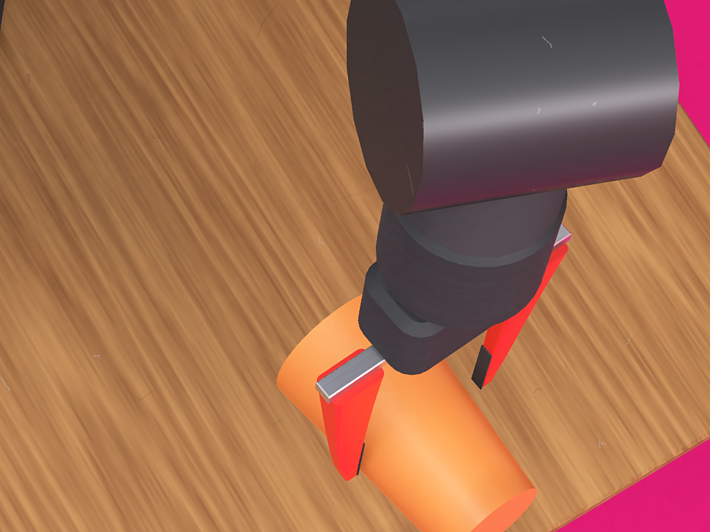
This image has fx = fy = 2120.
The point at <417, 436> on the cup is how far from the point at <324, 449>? About 17.1 cm.
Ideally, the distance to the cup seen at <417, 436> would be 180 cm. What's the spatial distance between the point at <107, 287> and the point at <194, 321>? About 4.8 cm.
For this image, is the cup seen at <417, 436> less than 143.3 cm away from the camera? Yes.
